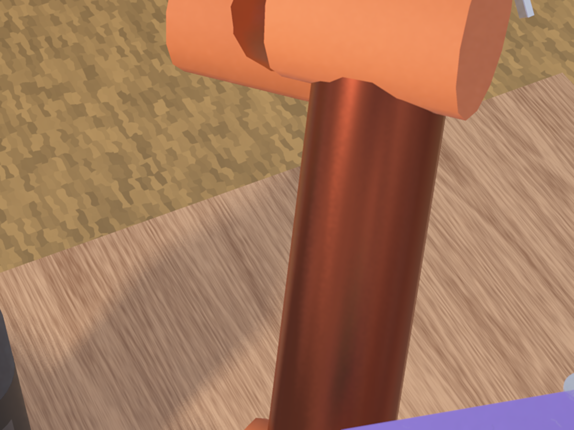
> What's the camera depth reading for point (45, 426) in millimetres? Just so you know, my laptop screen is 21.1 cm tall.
Point (45, 426) sits about 1150 mm away.
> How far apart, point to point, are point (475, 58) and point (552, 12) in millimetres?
Somewhere around 2228 mm.
